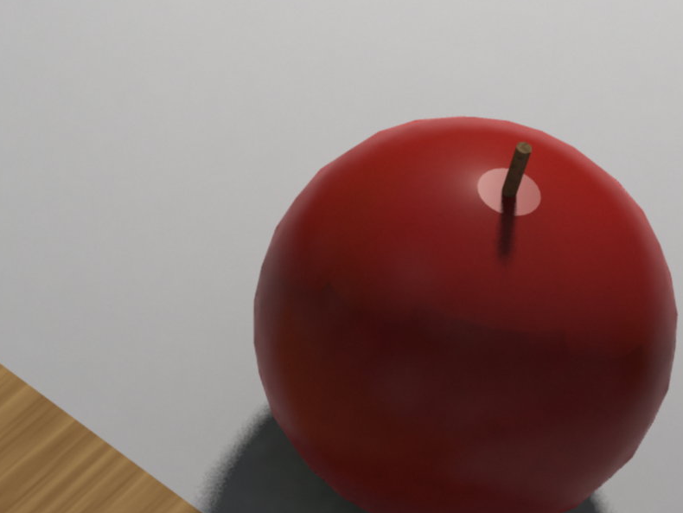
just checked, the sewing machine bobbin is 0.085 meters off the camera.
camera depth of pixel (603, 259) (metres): 0.34
